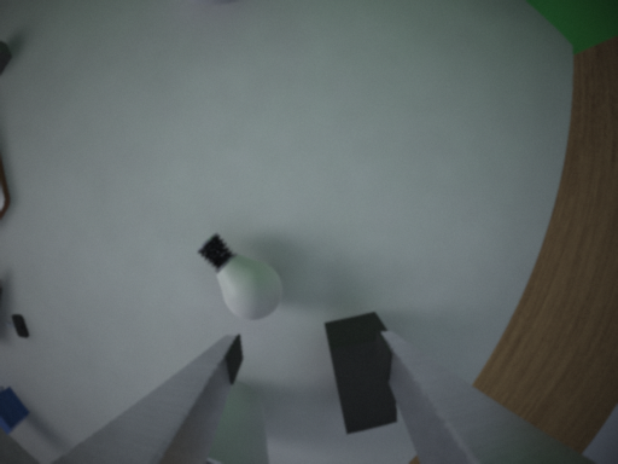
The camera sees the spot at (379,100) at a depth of 16.1 cm.
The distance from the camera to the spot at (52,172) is 15.6 cm.
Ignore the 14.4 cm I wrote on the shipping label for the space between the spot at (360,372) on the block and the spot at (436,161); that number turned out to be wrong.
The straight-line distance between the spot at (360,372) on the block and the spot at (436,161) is 13.9 cm.
